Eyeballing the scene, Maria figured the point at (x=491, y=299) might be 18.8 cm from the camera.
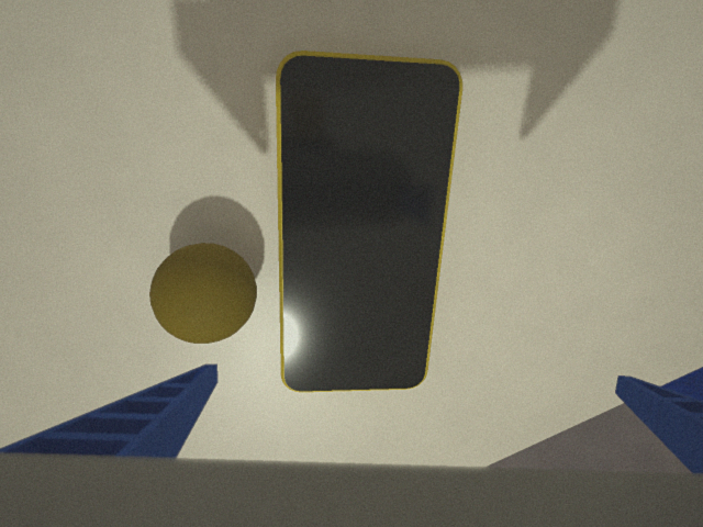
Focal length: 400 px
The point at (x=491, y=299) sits 21.1 cm from the camera.
